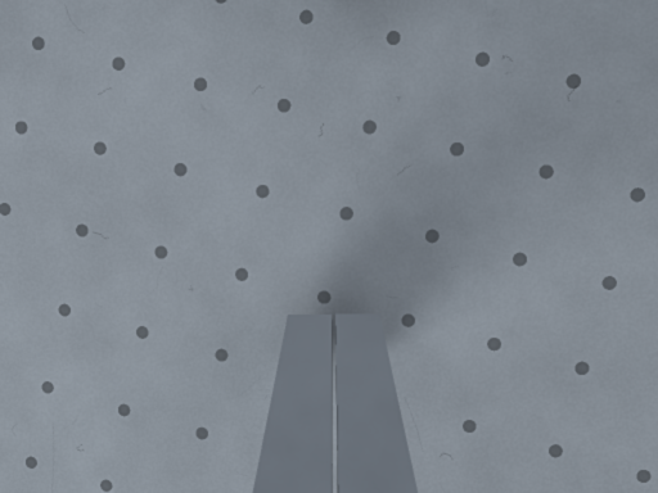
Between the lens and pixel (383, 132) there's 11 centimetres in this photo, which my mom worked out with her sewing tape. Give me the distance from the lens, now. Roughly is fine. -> 11 centimetres
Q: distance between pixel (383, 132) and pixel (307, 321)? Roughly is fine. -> approximately 5 centimetres
